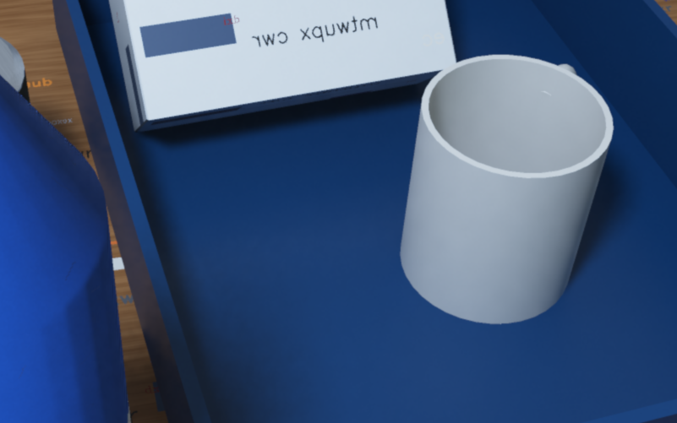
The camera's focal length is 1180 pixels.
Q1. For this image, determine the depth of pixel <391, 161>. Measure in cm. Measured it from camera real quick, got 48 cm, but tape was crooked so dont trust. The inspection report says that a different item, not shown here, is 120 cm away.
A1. That's 64 cm.

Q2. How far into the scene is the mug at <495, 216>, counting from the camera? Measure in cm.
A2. Around 51 cm.

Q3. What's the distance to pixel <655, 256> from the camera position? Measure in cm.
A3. That's 60 cm.

